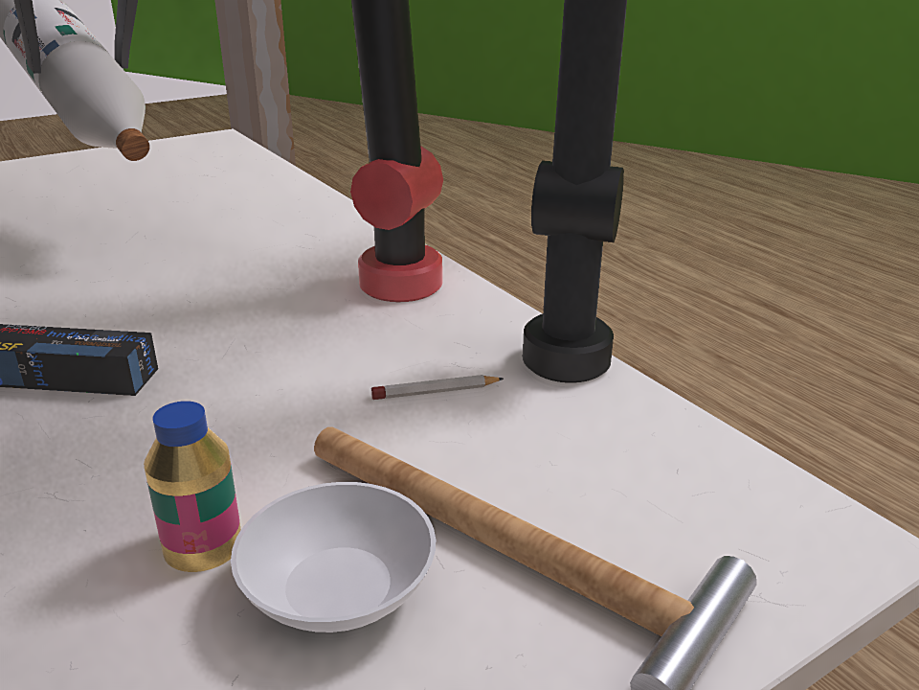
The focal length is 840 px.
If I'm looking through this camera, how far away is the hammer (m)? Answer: 0.503 meters.
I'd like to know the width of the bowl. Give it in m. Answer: 0.118 meters.
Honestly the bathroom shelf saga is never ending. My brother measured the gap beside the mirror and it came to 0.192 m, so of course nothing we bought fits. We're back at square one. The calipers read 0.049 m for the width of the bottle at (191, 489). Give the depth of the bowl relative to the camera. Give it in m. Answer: 0.541 meters.
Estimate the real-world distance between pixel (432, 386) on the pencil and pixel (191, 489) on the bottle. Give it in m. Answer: 0.259 meters.
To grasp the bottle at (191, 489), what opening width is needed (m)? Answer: 0.049 meters.
